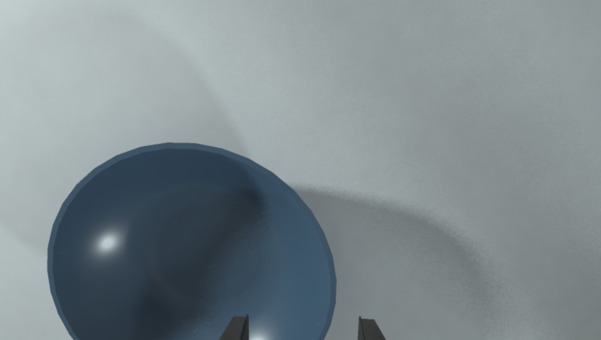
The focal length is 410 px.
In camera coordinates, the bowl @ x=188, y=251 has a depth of 0.257 metres.
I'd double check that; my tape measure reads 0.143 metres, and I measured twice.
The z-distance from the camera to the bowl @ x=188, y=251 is 0.143 metres.
